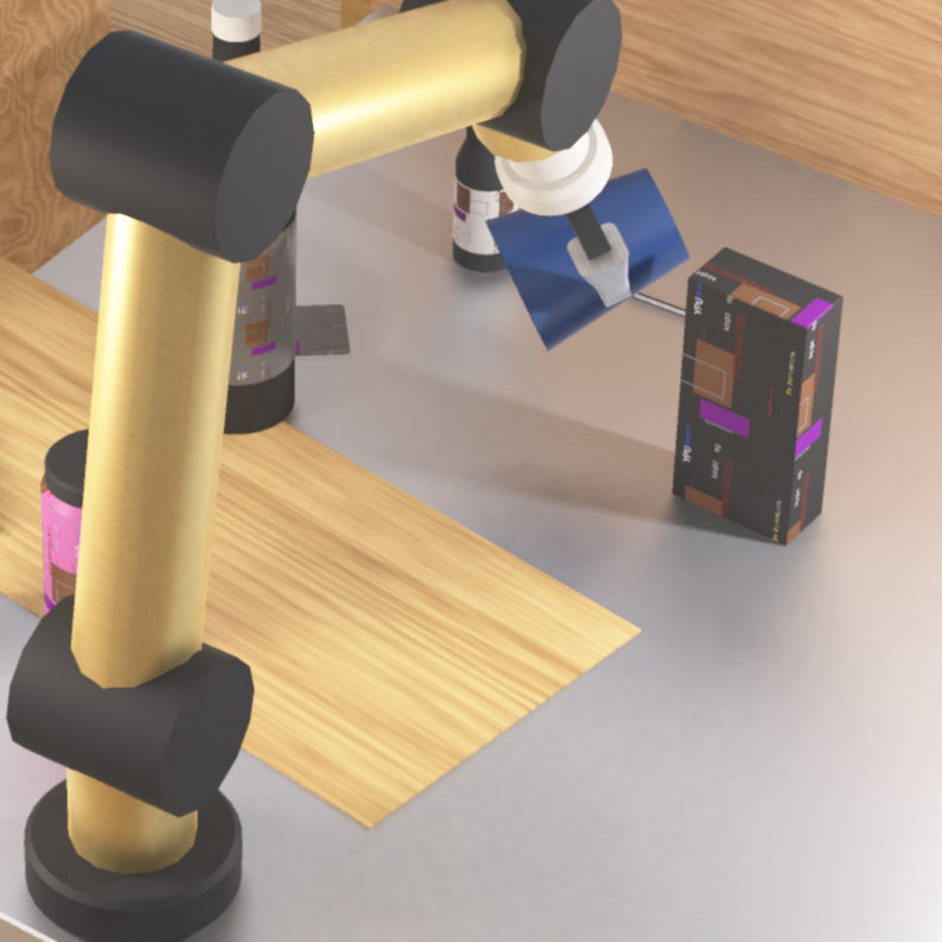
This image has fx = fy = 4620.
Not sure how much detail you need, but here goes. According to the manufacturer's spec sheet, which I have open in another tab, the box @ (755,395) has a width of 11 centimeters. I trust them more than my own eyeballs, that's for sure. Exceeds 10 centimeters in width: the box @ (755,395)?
Yes.

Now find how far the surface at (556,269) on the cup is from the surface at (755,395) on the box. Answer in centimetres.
About 17 centimeters.

